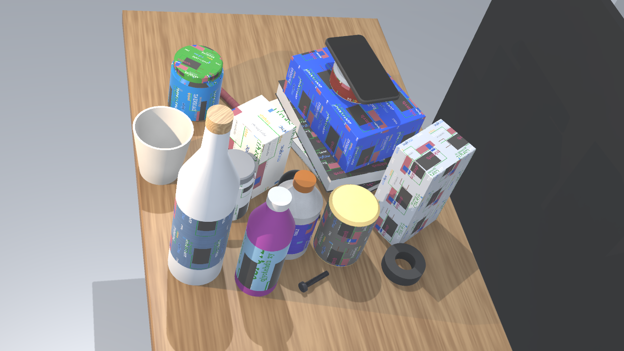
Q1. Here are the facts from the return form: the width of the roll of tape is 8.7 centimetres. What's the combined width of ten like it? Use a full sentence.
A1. That comes to 87 centimetres.

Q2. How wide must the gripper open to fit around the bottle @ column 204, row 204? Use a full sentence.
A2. The bottle @ column 204, row 204 measures 10.2 centimetres across.

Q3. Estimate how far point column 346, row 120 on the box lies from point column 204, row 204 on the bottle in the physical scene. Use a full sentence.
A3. The segment joining point column 204, row 204 on the bottle and point column 346, row 120 on the box has a length of 43.4 centimetres.

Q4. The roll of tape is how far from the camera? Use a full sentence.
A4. The roll of tape is at a depth of 151 centimetres.

